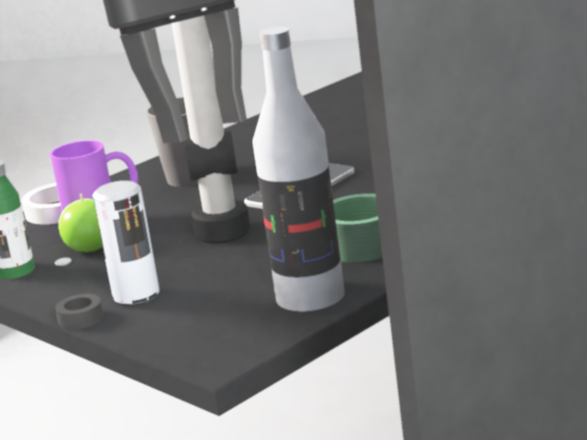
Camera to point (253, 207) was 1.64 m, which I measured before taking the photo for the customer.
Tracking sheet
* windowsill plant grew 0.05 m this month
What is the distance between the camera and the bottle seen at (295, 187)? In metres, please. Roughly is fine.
~1.31 m

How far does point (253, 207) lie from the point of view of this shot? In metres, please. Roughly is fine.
1.64 m

